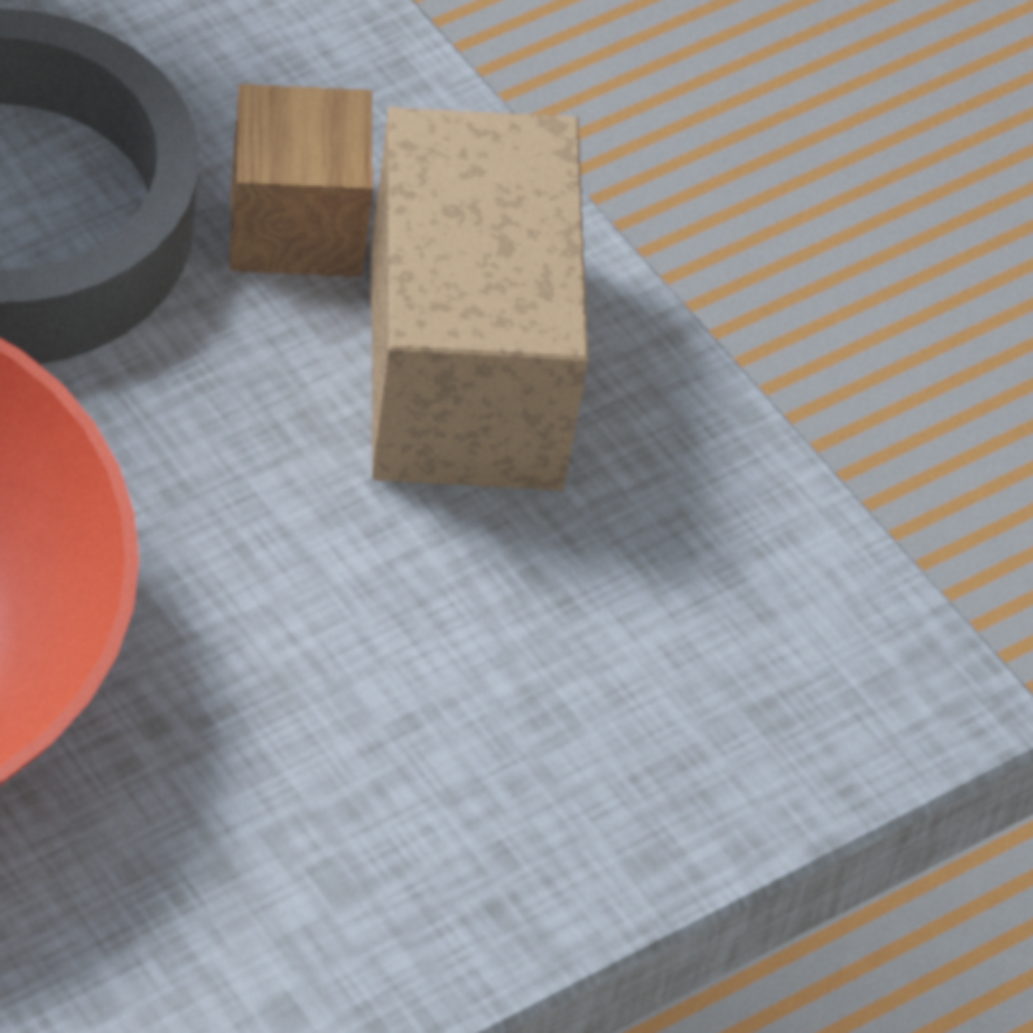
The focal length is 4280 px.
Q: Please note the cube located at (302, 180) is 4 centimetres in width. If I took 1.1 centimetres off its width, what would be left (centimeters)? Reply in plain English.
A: That would be 2.9 centimetres.
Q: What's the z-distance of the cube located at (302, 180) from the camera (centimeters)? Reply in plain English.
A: The camera is 123.4 centimetres from the cube located at (302, 180).
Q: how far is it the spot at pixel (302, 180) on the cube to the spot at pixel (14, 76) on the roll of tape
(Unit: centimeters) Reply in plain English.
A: Straight line: 10.8 centimetres.
